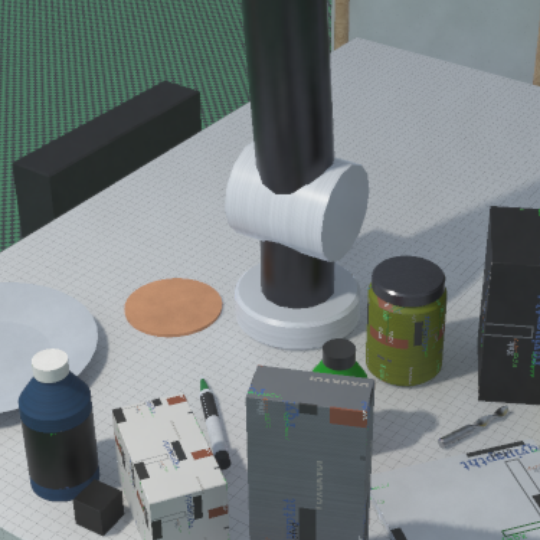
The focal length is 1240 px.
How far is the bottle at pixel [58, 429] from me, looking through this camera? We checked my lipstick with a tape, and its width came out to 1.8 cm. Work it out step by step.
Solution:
True size ≈ 6.0 cm
Endpoints: (22, 430), (93, 420)
Apparent size = √((93 − 22)² + (430 − 420)²) = 72 px
Distance from the camera = focal length × true size / apparent size = 1240 × 6.0 / 72 = 103.3 cm
